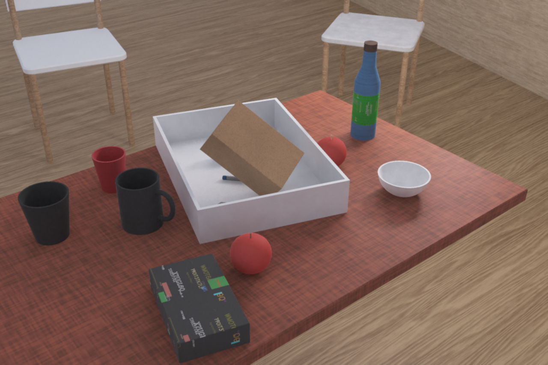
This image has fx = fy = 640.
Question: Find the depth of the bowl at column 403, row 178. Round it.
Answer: 136 centimeters

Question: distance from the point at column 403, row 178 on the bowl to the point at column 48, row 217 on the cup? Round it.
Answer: 71 centimeters

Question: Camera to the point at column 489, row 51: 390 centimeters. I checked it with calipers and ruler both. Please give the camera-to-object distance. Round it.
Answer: 390 centimeters

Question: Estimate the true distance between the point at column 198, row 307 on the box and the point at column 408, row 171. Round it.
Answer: 60 centimeters

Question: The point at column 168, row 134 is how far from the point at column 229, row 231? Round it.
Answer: 40 centimeters

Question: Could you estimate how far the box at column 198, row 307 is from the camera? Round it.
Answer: 98 centimeters

